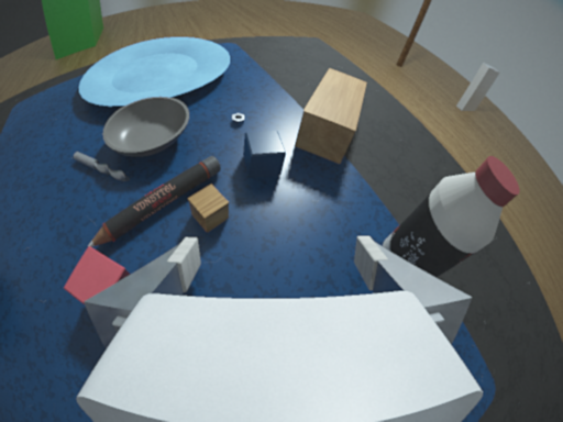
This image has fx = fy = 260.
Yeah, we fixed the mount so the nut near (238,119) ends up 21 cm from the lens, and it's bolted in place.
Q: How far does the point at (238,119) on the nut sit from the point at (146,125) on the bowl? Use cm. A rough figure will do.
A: 8
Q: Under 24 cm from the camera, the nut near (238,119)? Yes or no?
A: yes
